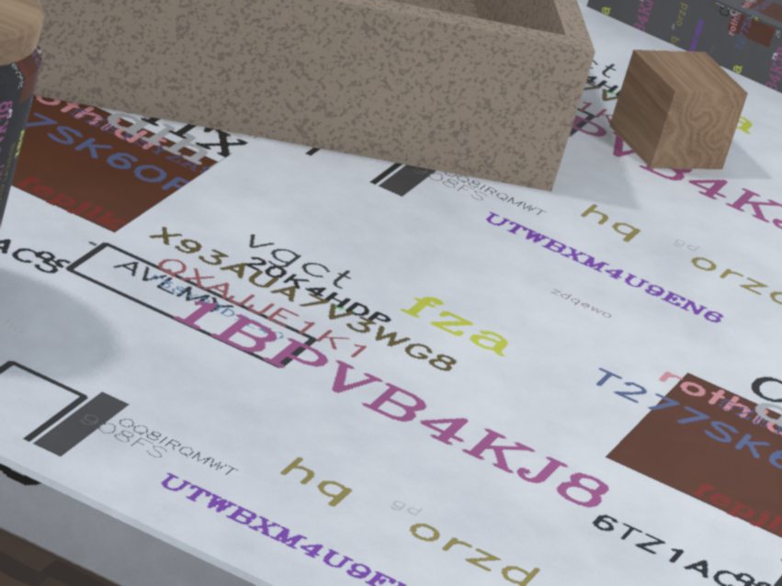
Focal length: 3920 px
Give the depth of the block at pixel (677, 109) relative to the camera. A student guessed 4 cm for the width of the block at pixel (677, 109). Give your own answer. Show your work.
Real span ~ 5.9 cm
Edge pixels: (620, 92), (735, 128)
Span in the image = sqrt((735 - 620)**2 + (128 - 92)**2) = 121 px
Distance = focal length * real span / span in the image = 3920 * 5.9 / 121 = 191.1 cm
